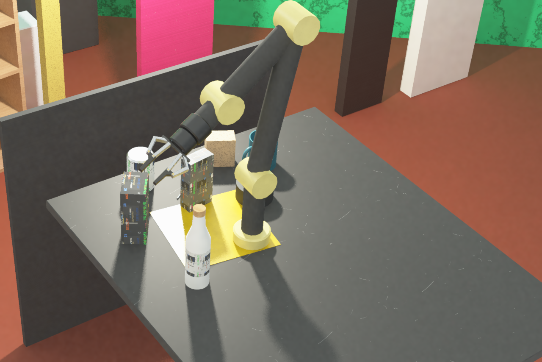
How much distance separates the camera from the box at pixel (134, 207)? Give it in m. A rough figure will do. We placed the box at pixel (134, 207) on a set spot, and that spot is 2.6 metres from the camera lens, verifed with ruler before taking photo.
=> 2.6 metres
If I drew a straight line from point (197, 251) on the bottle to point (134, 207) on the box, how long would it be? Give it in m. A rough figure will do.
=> ~0.2 metres
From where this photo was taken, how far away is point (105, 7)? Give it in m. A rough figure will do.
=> ~5.3 metres
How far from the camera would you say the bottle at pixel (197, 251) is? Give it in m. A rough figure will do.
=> ~2.5 metres
